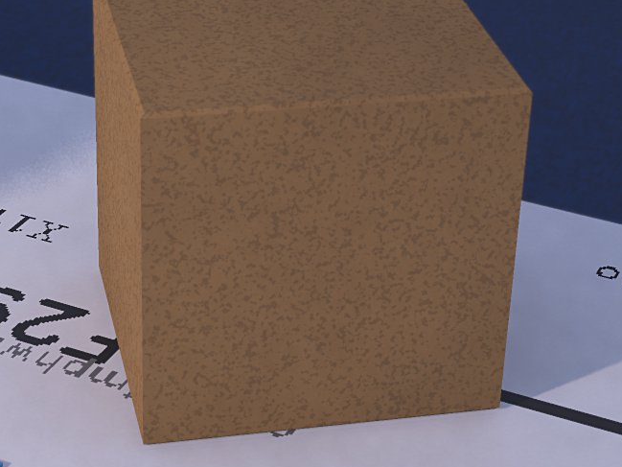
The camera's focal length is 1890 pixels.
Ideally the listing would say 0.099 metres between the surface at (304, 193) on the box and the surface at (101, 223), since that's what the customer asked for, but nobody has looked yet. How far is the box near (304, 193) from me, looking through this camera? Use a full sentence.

Measured from the camera, the box near (304, 193) is 0.331 metres away.

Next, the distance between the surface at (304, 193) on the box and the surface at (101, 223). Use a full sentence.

The surface at (304, 193) on the box and the surface at (101, 223) are 0.075 metres apart.

